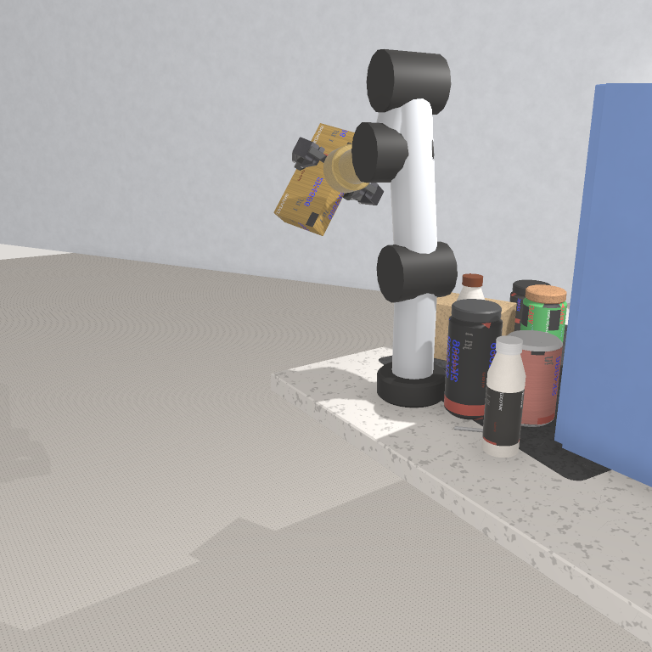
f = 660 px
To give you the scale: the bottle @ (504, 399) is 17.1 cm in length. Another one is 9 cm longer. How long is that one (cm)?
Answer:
26.1 cm
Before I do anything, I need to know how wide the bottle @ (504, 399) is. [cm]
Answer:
5.1 cm
